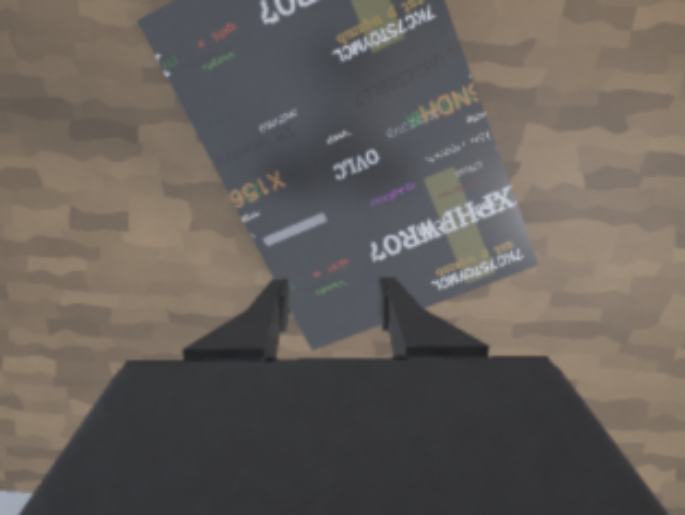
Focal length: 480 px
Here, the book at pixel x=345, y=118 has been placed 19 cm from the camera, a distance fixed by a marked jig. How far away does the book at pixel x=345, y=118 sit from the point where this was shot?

Depth: 19 cm.

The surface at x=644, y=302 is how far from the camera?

24 cm from the camera.

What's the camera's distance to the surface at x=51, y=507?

That's 7 cm.

